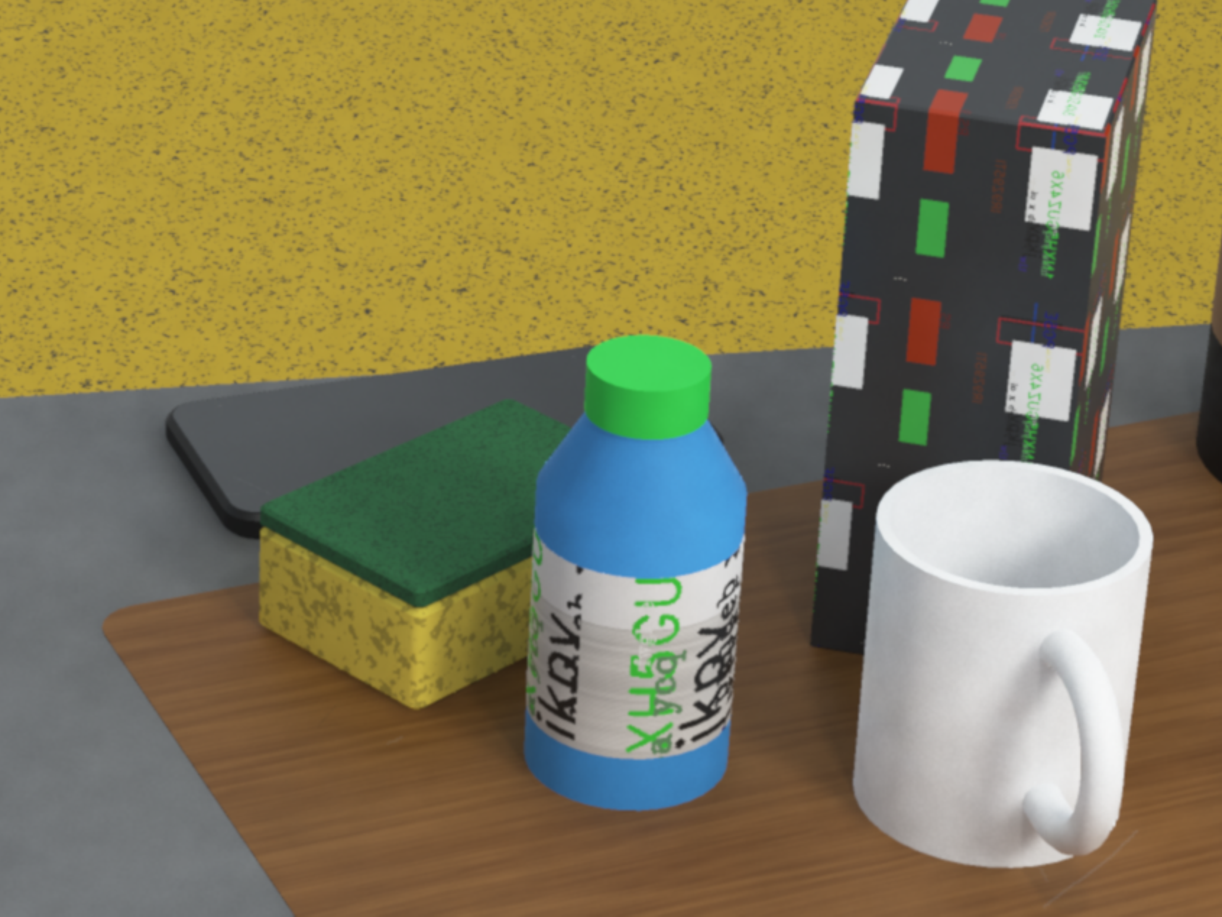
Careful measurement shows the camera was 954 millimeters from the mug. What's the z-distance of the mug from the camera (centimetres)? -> 95.4 centimetres
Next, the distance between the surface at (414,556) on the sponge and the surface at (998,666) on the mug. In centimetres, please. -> 15.5 centimetres
